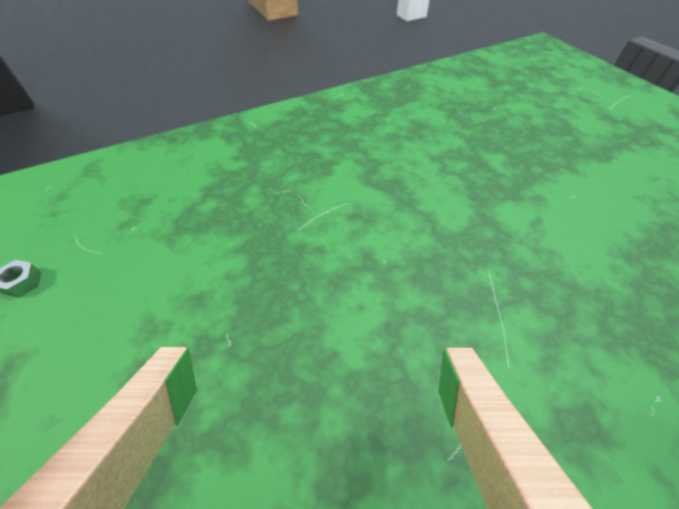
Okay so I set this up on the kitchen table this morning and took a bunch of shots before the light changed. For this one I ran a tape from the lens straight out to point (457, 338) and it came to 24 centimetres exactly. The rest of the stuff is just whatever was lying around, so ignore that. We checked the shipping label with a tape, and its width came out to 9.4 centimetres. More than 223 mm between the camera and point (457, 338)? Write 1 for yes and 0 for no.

1

